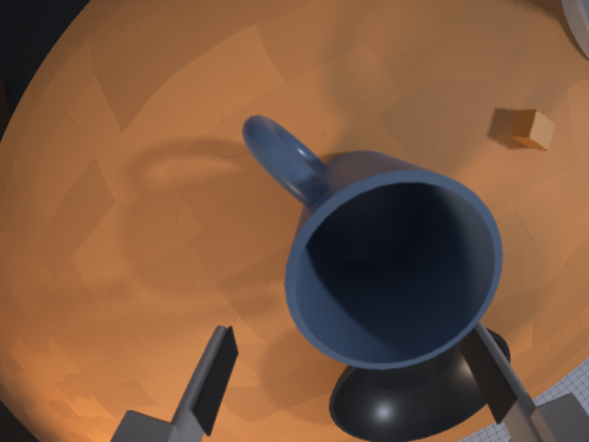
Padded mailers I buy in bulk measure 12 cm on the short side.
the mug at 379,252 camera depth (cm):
16
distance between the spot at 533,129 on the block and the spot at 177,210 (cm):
22.2
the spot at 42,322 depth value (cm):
23.7
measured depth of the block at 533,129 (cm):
11.2
